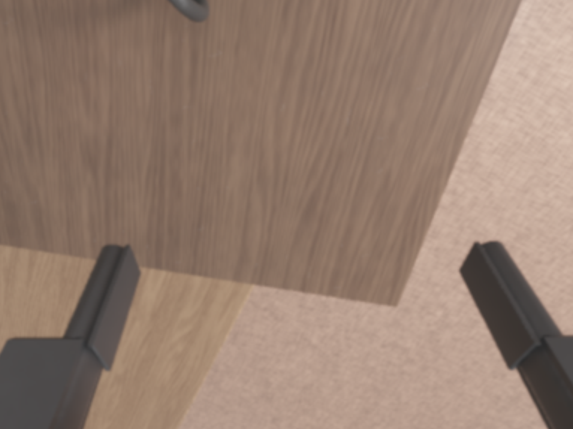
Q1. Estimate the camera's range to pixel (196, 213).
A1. 33.2 cm

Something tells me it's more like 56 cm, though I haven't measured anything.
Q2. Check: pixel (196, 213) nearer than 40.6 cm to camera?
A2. Yes

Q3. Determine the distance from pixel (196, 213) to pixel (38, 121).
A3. 16 cm

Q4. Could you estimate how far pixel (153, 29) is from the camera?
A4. 24.4 cm

